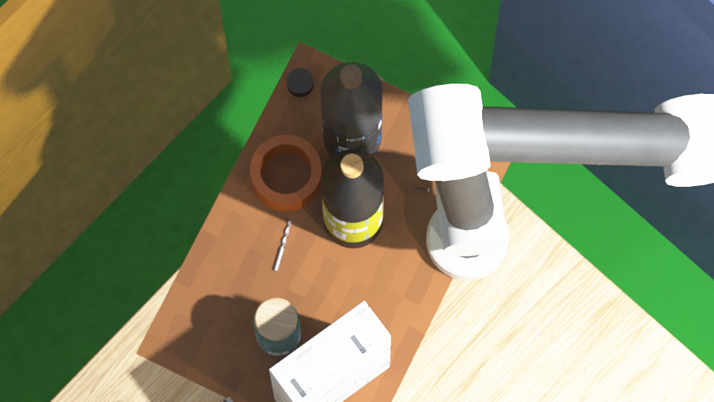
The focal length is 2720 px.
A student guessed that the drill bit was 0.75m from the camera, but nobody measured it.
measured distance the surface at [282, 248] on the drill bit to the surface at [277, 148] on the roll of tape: 0.15m
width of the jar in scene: 0.06m
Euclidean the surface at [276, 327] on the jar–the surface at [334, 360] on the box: 0.16m
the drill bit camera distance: 4.01m
